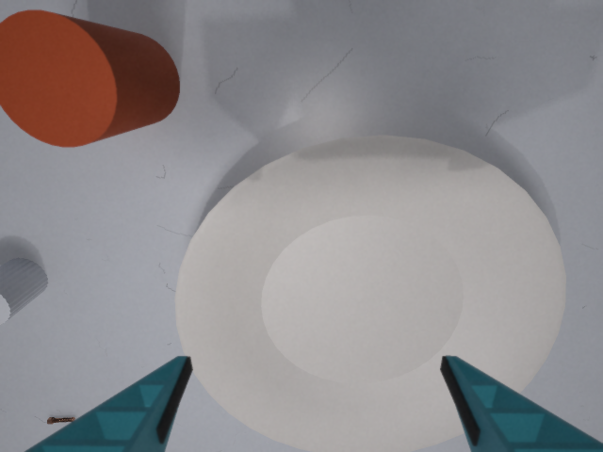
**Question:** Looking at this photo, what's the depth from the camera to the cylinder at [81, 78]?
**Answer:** 116 mm

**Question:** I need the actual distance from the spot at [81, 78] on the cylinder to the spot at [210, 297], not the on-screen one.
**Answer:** 125 mm

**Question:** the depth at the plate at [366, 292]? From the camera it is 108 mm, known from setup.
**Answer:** 108 mm

